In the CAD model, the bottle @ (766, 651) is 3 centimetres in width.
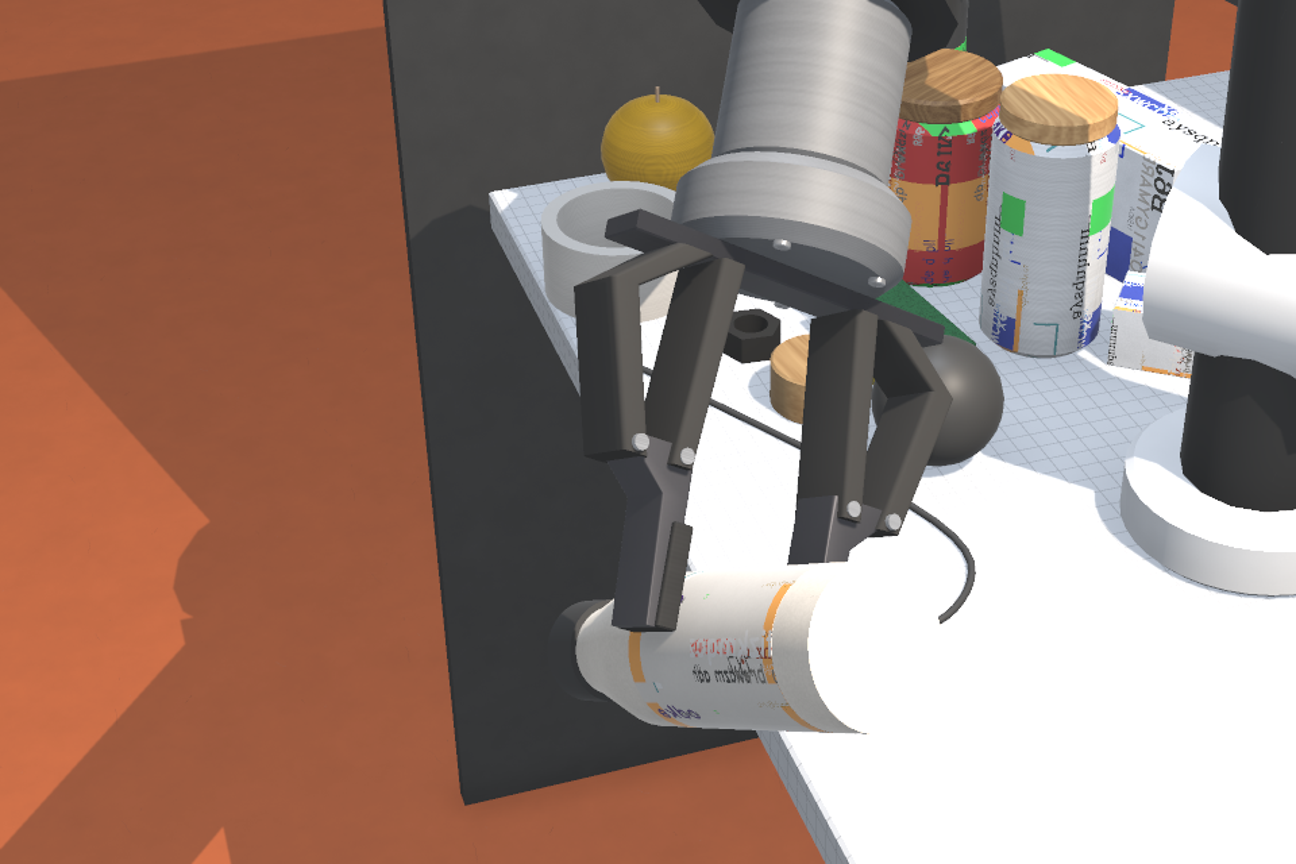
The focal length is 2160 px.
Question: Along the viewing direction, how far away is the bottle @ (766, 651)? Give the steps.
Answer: Physical span = 3.0 cm (given)
Endpoints: (744, 569), (744, 729)
Span in the image = 729 − 569 = 160 px
Depth = focal length × physical span ÷ span in the image = 2160 × 3.0 ÷ 160 = 40.5 cm
